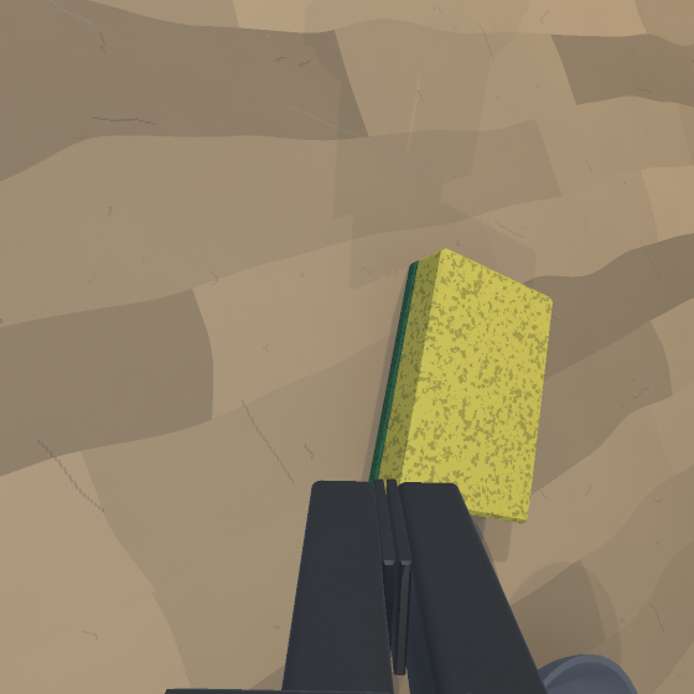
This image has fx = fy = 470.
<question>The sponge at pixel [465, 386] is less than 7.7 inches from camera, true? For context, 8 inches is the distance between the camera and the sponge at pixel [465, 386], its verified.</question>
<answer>no</answer>
